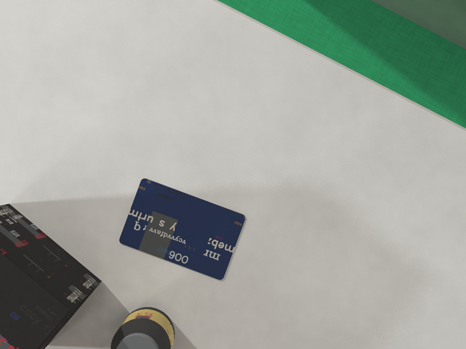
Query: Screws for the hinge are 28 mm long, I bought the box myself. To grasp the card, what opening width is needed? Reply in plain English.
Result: roughly 54 mm
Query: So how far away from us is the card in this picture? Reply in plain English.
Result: It's 918 mm away.
